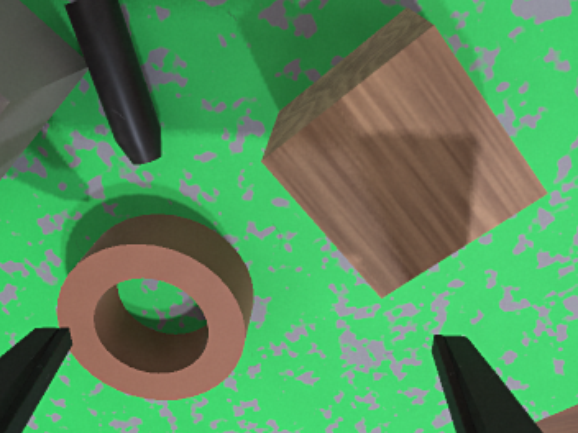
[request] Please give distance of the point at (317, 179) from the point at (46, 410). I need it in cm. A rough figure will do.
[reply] 15 centimeters
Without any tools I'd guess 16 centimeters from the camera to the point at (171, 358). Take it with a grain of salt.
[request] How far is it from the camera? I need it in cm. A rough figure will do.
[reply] 17 centimeters
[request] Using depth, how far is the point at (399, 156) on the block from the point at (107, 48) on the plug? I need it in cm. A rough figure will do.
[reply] 7 centimeters
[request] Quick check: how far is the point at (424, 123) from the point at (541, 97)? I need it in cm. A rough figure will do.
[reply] 5 centimeters
